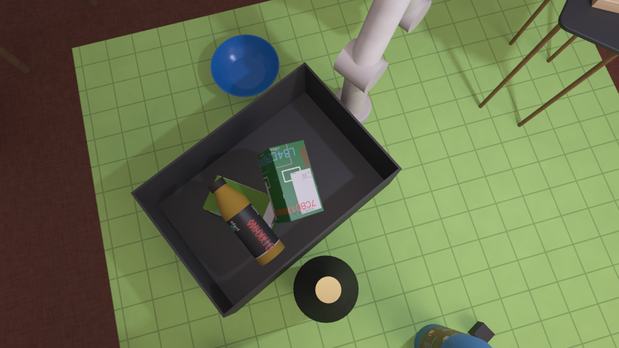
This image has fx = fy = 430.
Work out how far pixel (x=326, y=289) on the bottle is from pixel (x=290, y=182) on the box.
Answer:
23.7 centimetres
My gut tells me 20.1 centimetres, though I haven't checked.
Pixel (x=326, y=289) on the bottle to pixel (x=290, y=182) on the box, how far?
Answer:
23.7 centimetres
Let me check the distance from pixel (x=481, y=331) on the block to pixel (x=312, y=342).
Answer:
30 centimetres
